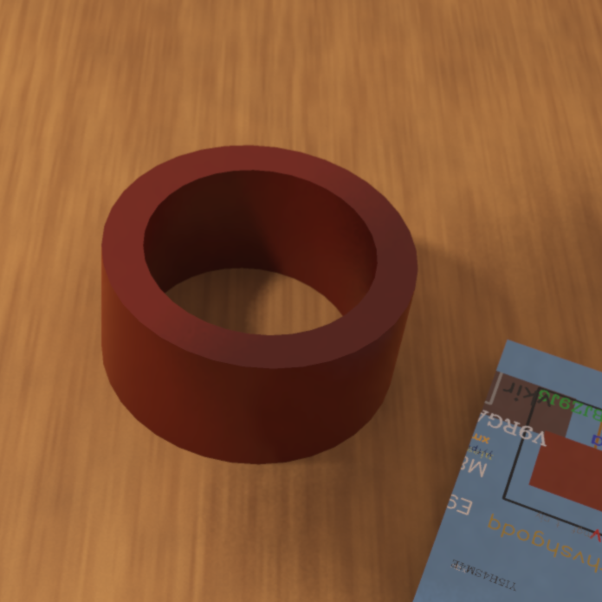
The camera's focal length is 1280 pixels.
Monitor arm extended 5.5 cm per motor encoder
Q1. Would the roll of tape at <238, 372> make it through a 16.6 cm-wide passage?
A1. Yes.

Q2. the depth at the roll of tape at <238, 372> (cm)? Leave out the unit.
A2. 38

